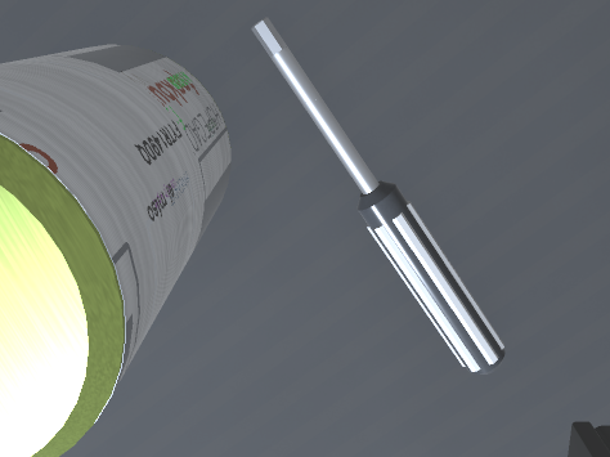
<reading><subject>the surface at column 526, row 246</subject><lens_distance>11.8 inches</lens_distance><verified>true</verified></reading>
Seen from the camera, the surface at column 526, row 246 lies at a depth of 11.8 inches.
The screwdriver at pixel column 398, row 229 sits 11 inches from the camera.
